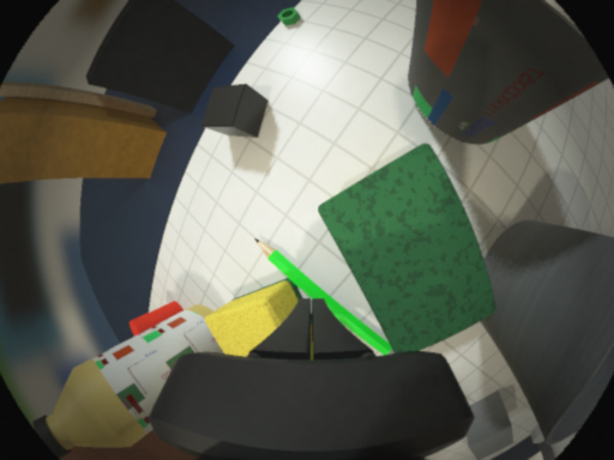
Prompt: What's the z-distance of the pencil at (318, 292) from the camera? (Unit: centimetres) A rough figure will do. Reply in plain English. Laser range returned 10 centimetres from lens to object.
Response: It's 10 centimetres, as stated.

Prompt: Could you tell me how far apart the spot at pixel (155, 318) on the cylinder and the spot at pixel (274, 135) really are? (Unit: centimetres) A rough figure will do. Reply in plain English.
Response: It comes to 16 centimetres.

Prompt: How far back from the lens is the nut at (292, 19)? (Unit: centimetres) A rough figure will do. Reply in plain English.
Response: The camera is 8 centimetres from the nut at (292, 19).

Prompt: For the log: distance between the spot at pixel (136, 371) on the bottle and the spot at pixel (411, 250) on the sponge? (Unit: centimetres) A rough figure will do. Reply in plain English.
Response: Straight line: 14 centimetres.

